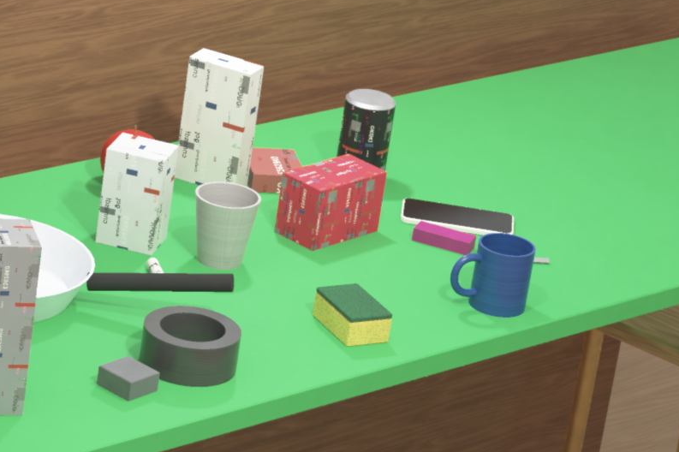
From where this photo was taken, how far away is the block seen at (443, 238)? 4.19 meters
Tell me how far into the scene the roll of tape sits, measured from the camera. 3.73 meters
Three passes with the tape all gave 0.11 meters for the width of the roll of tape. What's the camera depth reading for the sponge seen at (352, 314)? 3.86 meters
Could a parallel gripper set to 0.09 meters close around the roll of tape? nope
